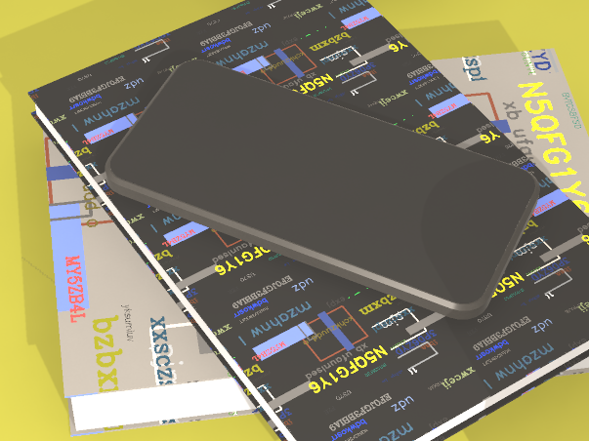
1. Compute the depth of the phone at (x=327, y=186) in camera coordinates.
558 millimeters
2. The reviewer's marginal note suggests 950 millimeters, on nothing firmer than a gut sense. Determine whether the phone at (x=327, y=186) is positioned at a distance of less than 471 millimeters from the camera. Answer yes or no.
No
